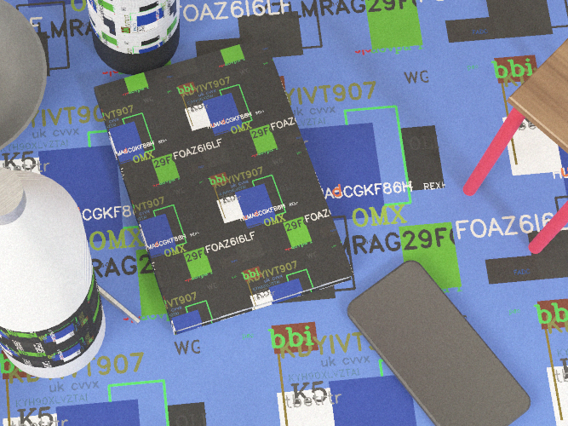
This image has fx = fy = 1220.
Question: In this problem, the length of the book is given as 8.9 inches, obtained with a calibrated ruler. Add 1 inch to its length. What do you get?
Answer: 9.9 inches.

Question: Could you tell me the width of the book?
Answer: 6.1 inches.

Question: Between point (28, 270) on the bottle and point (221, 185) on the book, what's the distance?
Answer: 12.1 inches.

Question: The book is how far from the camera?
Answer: 40 inches.

